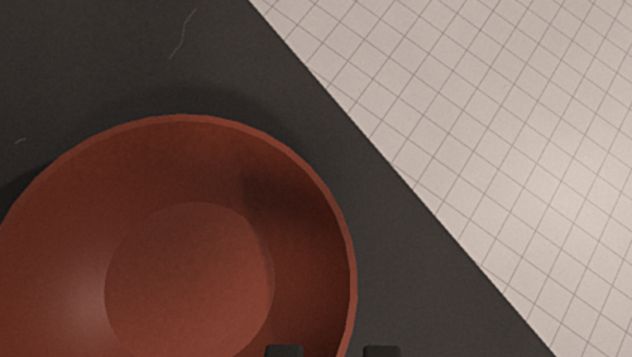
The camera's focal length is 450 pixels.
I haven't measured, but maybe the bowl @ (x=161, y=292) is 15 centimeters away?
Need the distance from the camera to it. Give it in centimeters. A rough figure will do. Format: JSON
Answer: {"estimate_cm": 20}
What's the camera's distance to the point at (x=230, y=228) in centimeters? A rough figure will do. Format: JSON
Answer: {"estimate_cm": 21}
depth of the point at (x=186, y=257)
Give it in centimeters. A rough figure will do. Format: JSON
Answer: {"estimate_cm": 21}
